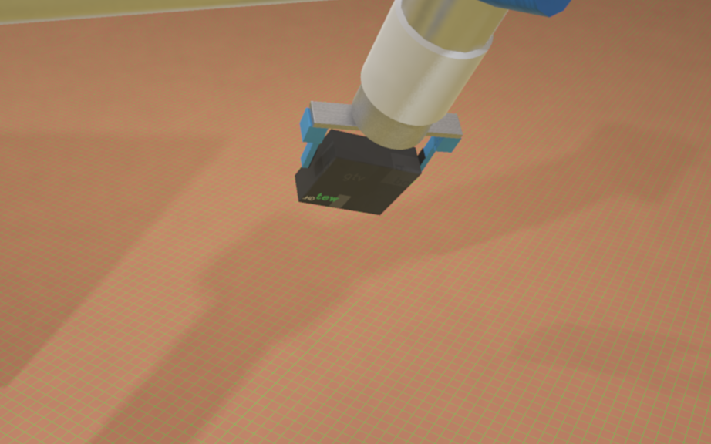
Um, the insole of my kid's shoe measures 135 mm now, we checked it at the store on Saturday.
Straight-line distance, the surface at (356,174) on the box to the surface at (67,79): 995 mm.
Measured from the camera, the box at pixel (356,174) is 651 mm away.
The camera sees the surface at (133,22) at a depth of 1779 mm.
